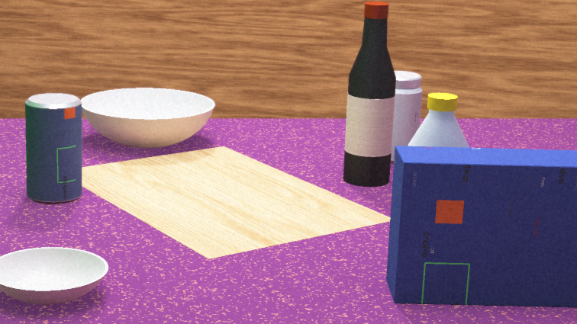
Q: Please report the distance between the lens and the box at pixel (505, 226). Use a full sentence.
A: The box at pixel (505, 226) has a depth from the camera of 114.8 centimeters.
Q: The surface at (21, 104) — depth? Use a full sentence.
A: The range from the camera to the surface at (21, 104) is 456.9 centimeters.
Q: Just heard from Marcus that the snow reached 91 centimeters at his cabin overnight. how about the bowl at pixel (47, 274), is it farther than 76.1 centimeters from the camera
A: yes
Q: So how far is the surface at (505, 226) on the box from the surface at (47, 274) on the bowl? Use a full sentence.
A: In the real scene, the surface at (505, 226) on the box and the surface at (47, 274) on the bowl are separated by 44.9 centimeters, point to point.
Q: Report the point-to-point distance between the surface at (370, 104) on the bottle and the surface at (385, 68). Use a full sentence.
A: The 3D distance between the surface at (370, 104) on the bottle and the surface at (385, 68) comes to 4.8 centimeters.
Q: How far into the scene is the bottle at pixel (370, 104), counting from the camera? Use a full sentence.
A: The depth of the bottle at pixel (370, 104) is 150.2 centimeters.
